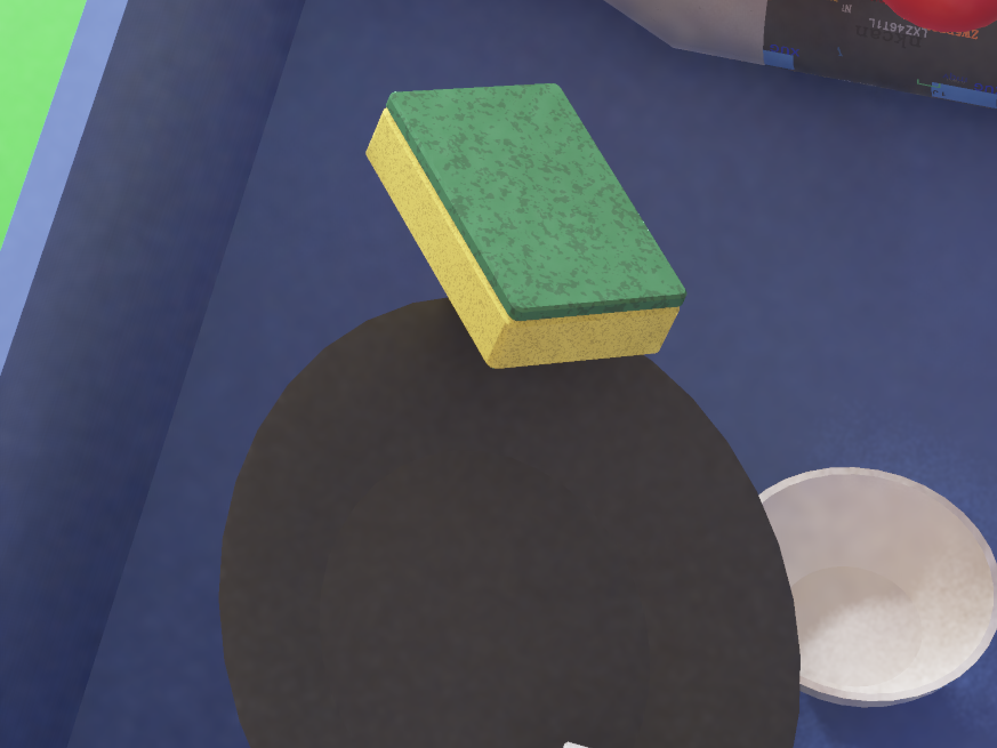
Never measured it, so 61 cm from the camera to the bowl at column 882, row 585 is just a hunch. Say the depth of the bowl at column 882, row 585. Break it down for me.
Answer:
Actual span ~ 7.2 cm
Opposite edges: (794, 600), (994, 558)
Span in the image = sqrt((994 - 794)**2 + (600 - 558)**2) = 204 px
Focal length ~ 4470 px
Distance from the camera = focal length * actual span / span in the image = 4470 * 7.2 / 204 = 157.8 cm
